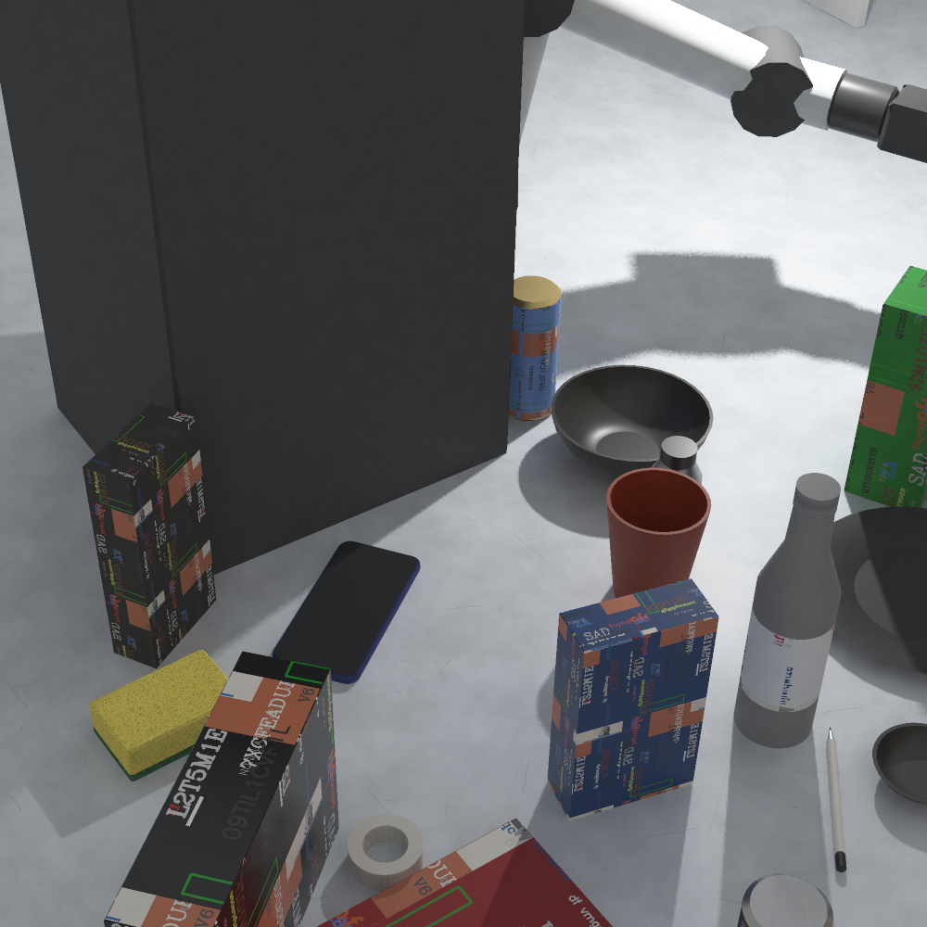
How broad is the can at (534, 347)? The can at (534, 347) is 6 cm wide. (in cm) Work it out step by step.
True span = 6.0 cm (as stated)
There's nothing to calculate: the width is 6.0 cm.
